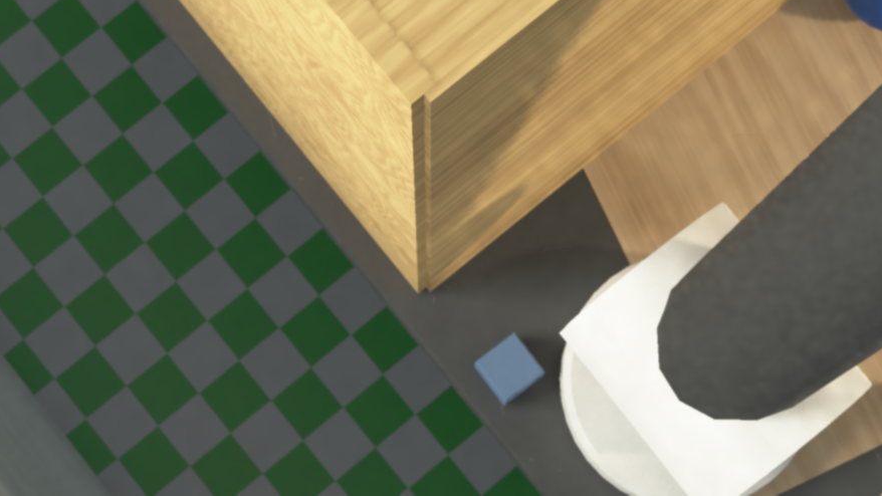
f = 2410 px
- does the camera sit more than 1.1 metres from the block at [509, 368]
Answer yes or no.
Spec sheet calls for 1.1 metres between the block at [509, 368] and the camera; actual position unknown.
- yes
